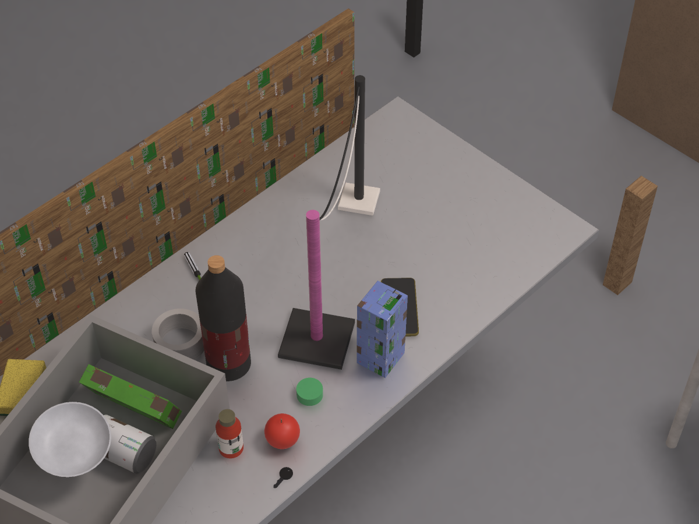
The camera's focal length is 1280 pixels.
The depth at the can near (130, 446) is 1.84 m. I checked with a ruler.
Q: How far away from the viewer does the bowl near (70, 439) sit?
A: 1.85 m.
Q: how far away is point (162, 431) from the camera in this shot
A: 1.92 m.
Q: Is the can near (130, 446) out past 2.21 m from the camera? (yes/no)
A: No.
